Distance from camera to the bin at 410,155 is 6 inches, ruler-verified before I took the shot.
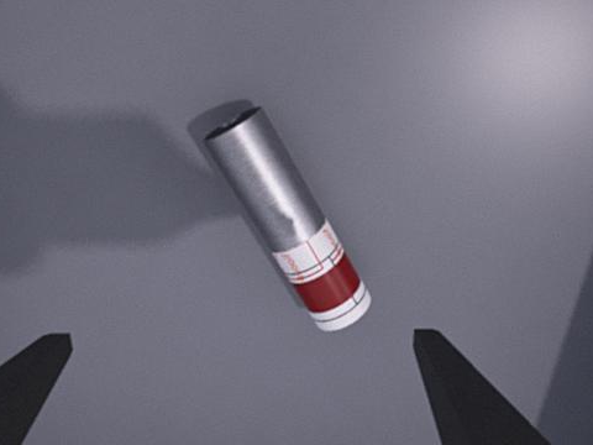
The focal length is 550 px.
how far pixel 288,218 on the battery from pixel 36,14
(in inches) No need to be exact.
approximately 3 inches
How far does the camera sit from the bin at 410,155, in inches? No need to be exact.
6 inches
